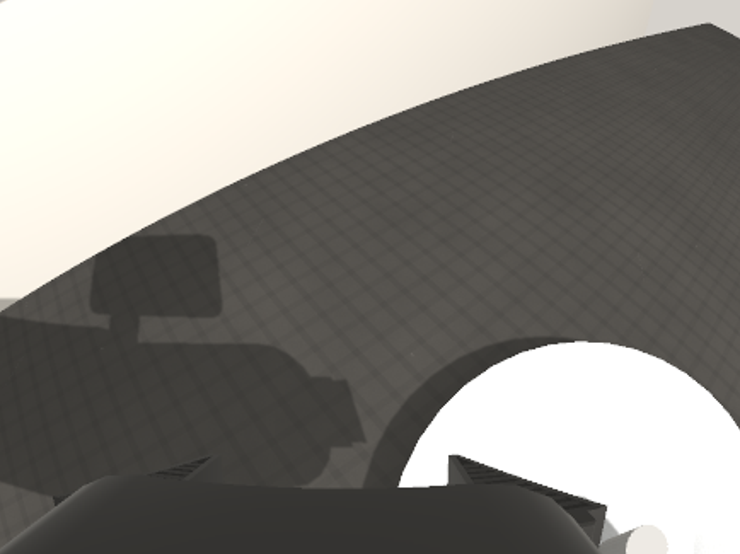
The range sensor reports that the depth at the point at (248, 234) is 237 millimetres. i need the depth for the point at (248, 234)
237 millimetres.

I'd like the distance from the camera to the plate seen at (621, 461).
148 millimetres.

